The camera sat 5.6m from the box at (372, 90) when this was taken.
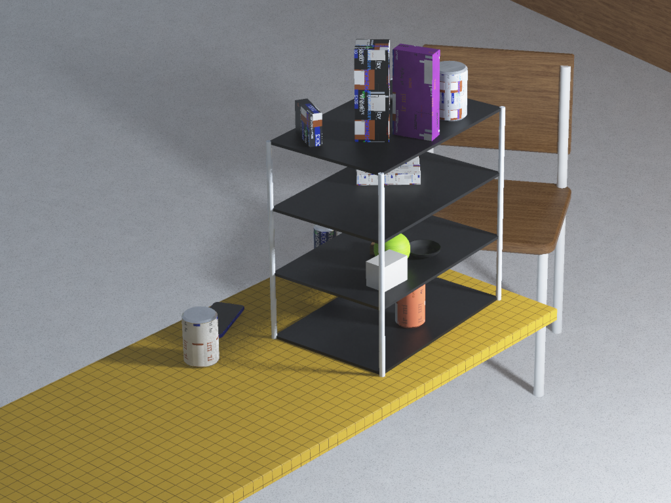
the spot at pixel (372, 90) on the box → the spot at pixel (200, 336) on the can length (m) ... 0.79
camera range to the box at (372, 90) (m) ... 5.6
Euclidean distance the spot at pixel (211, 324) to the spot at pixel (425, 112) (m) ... 0.79
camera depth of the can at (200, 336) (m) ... 5.73
